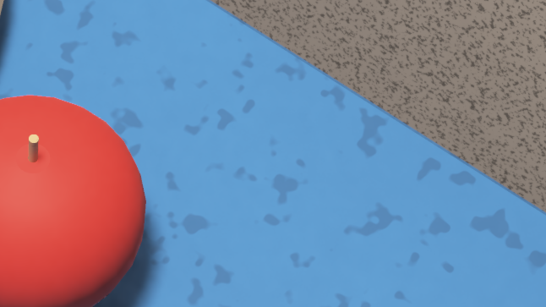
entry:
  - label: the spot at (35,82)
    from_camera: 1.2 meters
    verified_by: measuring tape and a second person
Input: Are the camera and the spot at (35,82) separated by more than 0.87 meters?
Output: Yes
